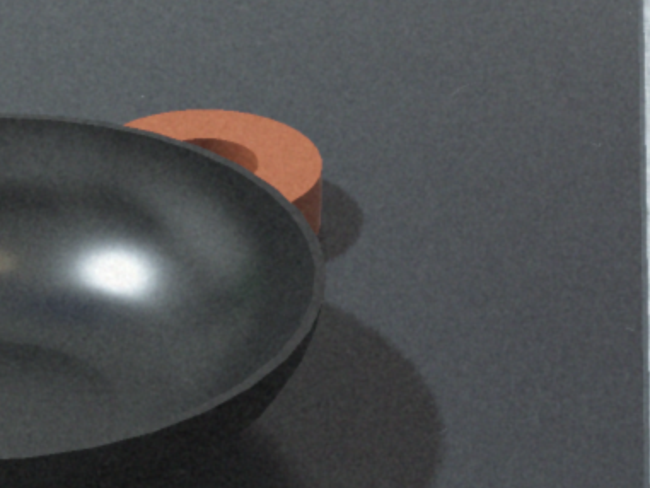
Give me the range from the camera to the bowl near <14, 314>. Approximately 952 millimetres.
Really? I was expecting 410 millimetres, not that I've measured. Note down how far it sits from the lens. Approximately 952 millimetres.
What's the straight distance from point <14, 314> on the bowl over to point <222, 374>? Approximately 74 millimetres.
